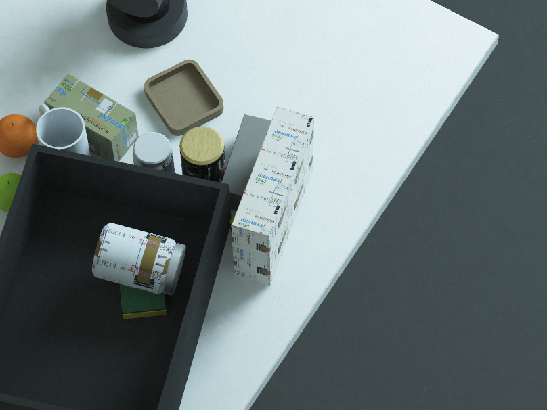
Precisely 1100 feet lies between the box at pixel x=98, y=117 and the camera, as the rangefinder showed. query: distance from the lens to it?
I think there's been a mix-up: it looks like 9.2 feet, not 1100 feet.
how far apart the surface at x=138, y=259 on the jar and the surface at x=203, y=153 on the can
They're about 0.6 feet apart.
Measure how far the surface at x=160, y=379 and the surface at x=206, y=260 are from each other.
Just about 0.6 feet.
